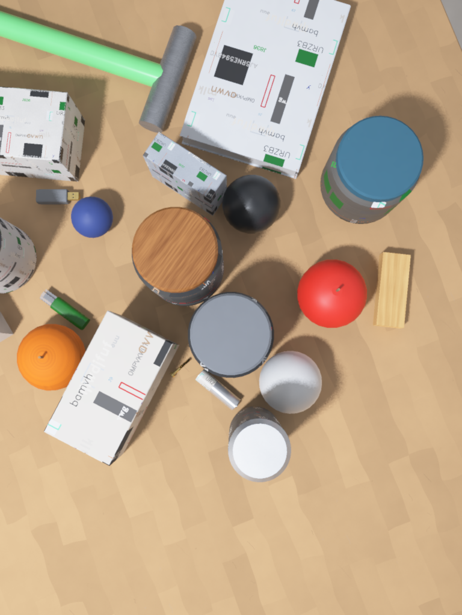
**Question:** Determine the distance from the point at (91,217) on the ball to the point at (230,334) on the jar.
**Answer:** ~19.2 cm

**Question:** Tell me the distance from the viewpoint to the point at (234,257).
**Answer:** ~67.4 cm

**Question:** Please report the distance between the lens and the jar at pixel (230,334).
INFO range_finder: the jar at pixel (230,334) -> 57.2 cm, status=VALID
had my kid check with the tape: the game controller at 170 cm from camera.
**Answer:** 57.2 cm

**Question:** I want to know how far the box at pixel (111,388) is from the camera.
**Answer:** ~59.1 cm

